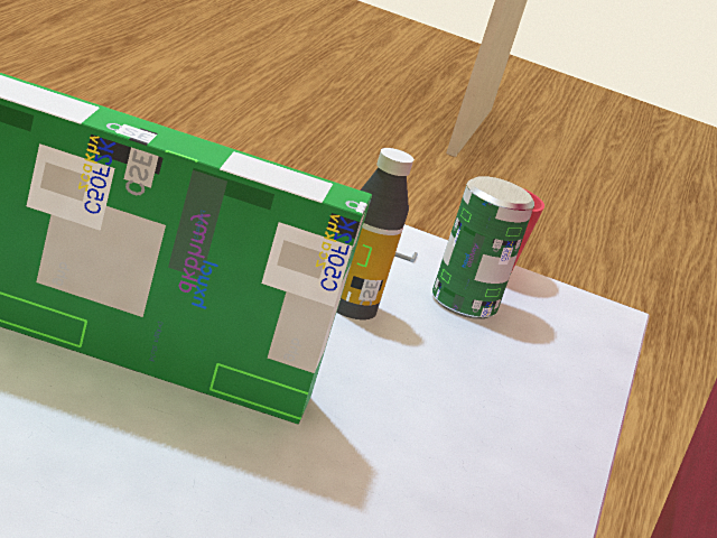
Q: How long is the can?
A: Approx. 0.4 feet.
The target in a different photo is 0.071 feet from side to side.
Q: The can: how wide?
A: Approx. 0.2 feet.
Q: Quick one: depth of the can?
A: Approx. 4.8 feet.
